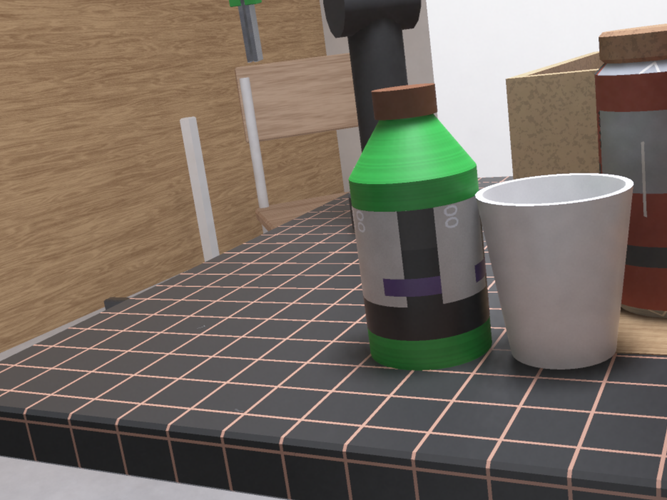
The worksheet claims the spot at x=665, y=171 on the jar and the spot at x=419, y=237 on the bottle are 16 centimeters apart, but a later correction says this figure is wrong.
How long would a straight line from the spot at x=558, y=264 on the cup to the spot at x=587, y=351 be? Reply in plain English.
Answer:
Going straight from the spot at x=558, y=264 on the cup to the spot at x=587, y=351 covers 5 centimeters.
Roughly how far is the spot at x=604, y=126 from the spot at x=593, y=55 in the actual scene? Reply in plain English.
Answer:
The distance from the spot at x=604, y=126 to the spot at x=593, y=55 is 30 centimeters.
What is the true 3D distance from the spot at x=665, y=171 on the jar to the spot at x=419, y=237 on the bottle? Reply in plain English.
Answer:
The distance from the spot at x=665, y=171 on the jar to the spot at x=419, y=237 on the bottle is 12 centimeters.
